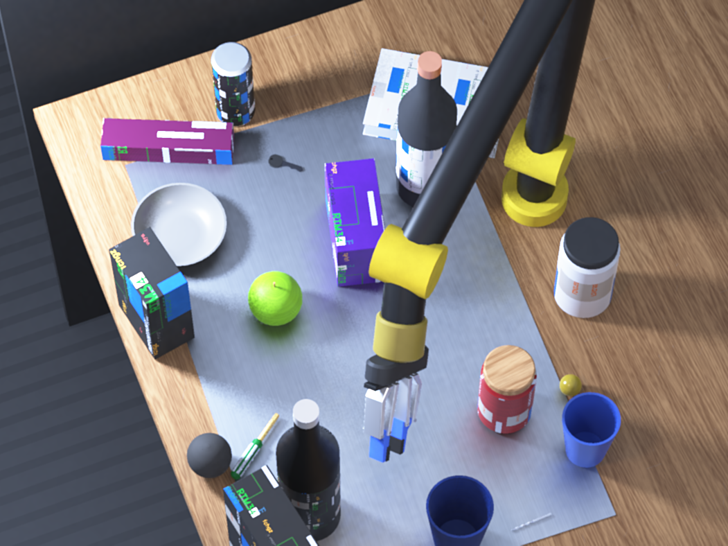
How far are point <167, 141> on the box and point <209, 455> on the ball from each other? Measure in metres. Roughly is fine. 0.5 m.
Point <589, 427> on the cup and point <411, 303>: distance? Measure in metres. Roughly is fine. 0.4 m.
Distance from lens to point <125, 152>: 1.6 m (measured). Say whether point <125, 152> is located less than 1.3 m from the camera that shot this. Nope.
